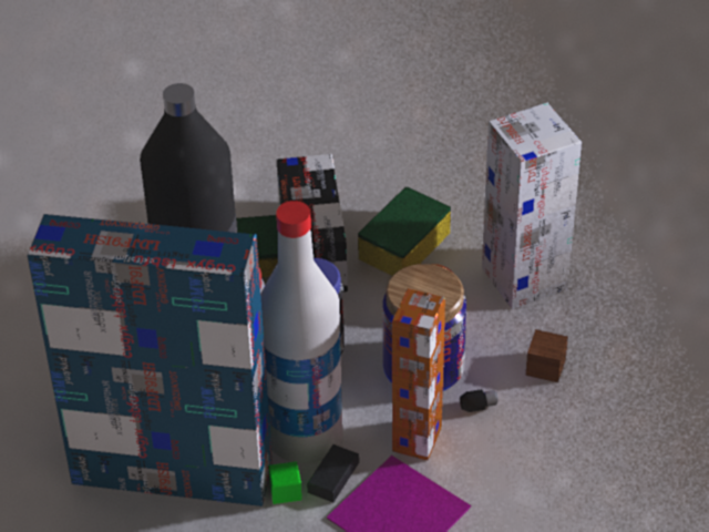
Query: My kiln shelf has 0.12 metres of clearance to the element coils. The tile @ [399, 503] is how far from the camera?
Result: about 1.77 metres
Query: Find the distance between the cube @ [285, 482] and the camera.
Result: about 1.76 metres
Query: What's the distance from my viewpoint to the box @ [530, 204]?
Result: about 1.86 metres
